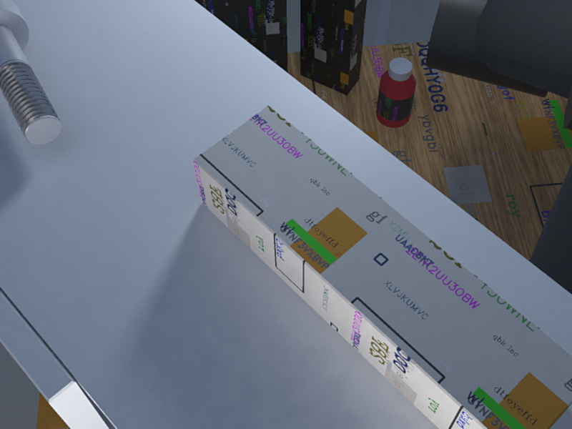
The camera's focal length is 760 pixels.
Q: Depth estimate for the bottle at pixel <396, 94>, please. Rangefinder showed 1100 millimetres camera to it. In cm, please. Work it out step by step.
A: Depth ≈ 110.0 cm (given)
No estimate is needed, so the answer is 110.0 cm.
